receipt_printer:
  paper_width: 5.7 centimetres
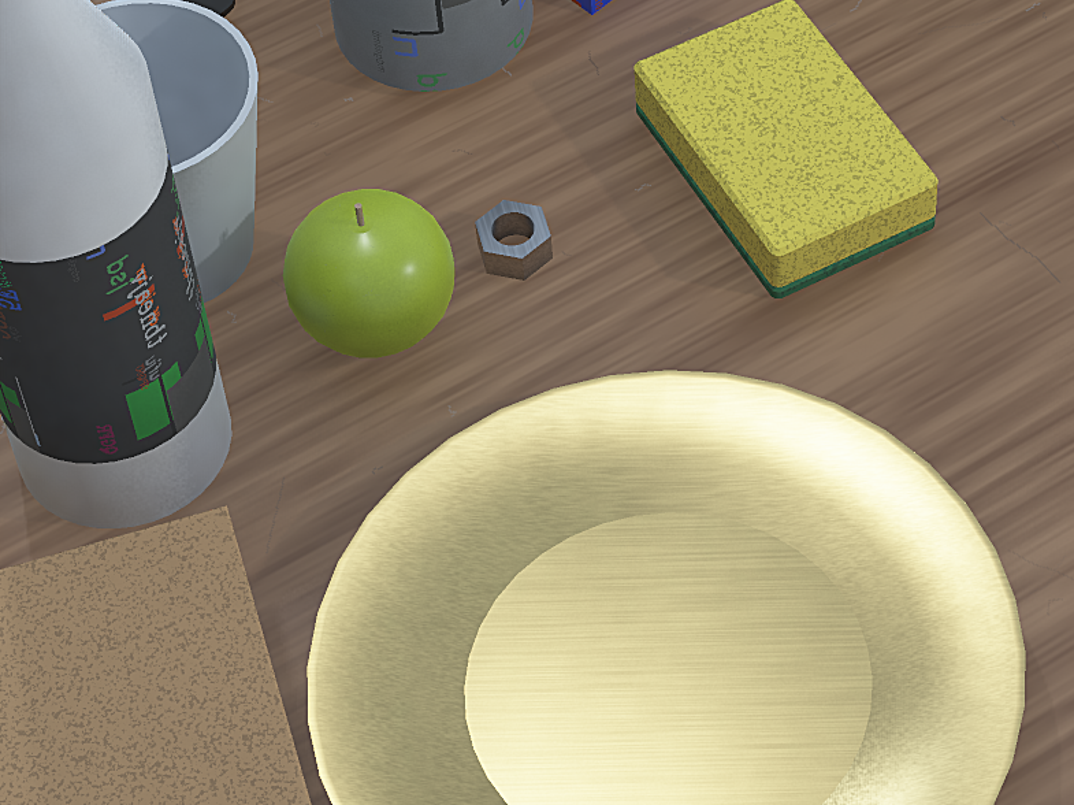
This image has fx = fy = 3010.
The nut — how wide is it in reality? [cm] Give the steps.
Depth ≈ 112.6 cm
Endpoints: (479, 250), (547, 230)
Apparent size = √((547 − 479)² + (250 − 230)²) = 71 px
Real size = depth × apparent size / focal length = 112.6 × 71 / 3010 = 2.7 cm
